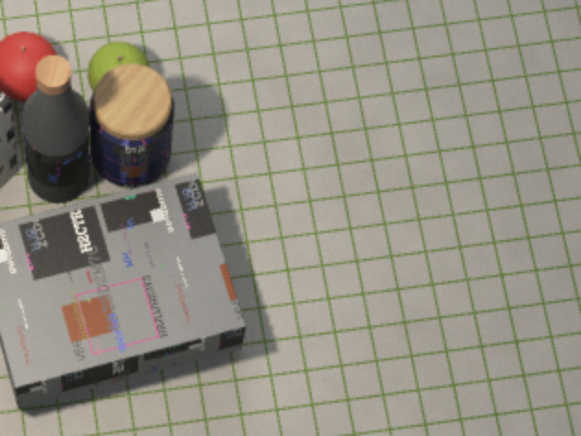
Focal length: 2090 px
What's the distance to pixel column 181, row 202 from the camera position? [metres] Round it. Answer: 1.9
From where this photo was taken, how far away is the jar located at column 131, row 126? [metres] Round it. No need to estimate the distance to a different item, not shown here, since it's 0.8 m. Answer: 1.9
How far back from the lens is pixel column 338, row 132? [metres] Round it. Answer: 2
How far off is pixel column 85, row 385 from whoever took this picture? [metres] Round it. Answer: 1.9
